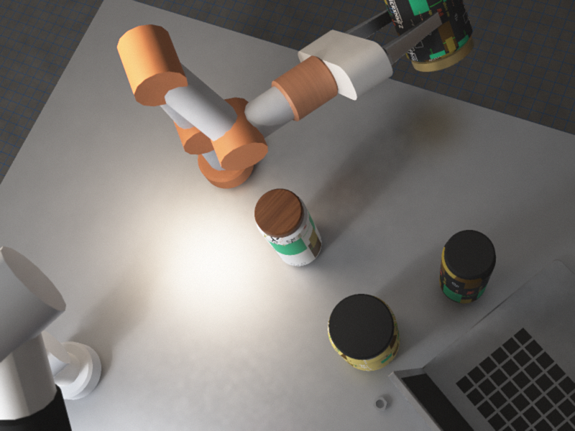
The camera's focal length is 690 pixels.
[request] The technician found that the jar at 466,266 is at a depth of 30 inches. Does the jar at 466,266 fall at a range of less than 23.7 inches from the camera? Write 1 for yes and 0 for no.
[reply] 0
